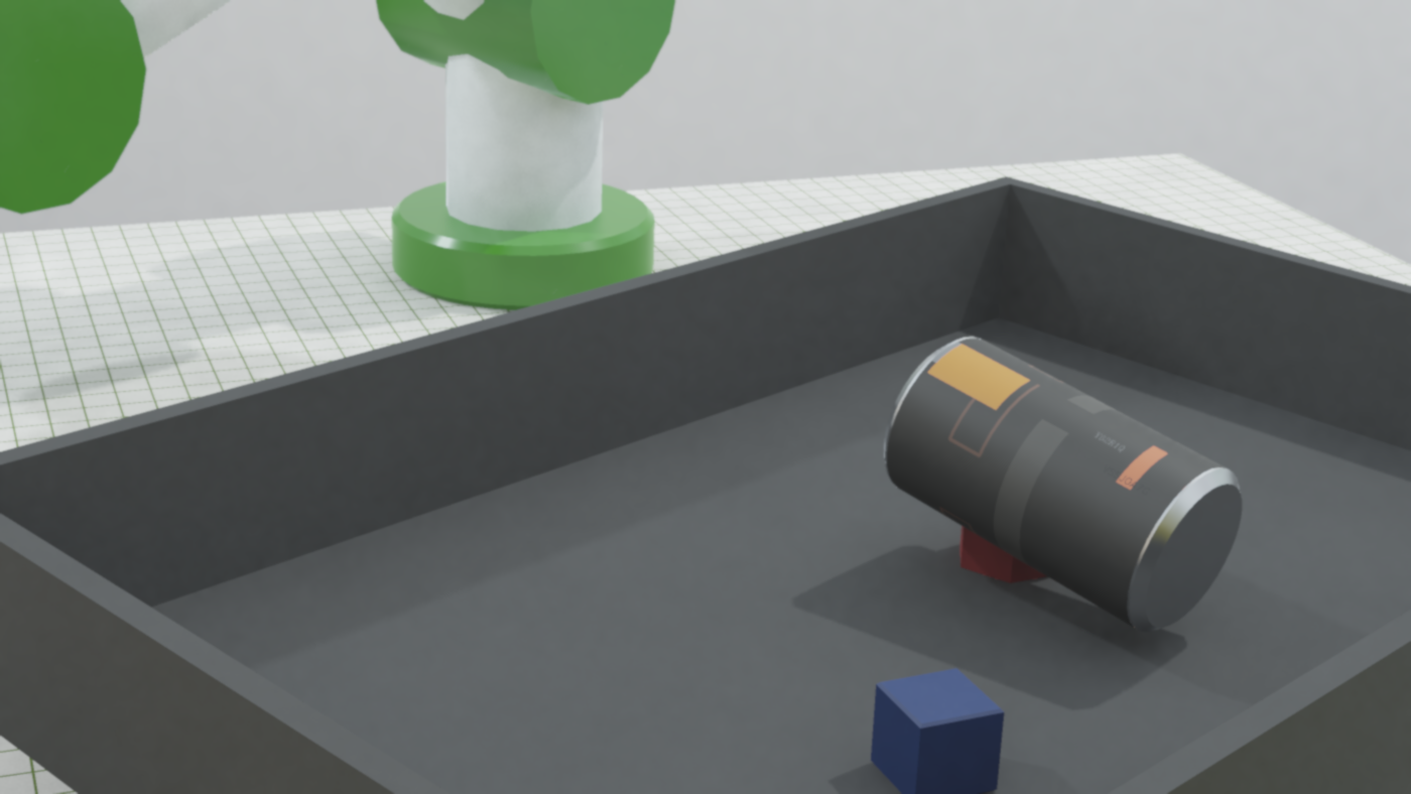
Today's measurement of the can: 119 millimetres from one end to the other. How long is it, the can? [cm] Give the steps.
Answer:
Physical span = 11.9 cm, as given
There's nothing to calculate: the length is 11.9 cm.
